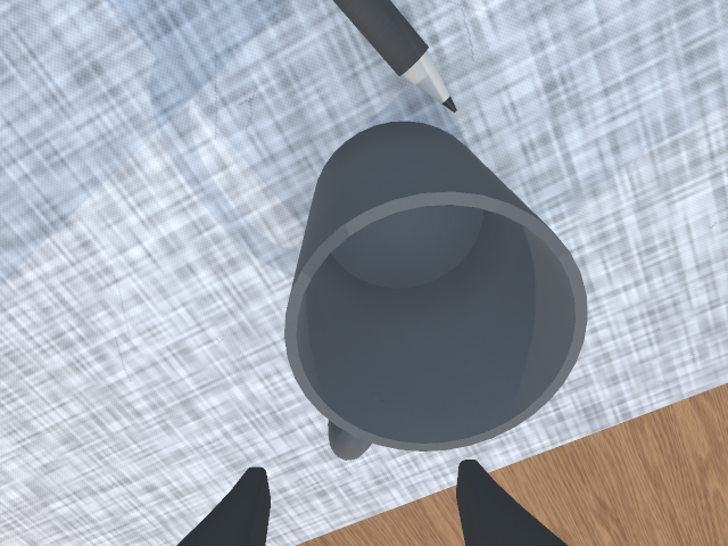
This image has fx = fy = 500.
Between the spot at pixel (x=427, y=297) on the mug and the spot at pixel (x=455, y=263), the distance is 2 centimetres.
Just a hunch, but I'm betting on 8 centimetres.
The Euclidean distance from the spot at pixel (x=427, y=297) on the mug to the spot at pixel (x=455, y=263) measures 2 centimetres.
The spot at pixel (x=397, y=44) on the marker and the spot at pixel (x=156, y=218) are 12 centimetres apart.
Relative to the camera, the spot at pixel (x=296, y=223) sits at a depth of 22 centimetres.
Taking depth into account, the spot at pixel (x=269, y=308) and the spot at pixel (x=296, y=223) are 4 centimetres apart.
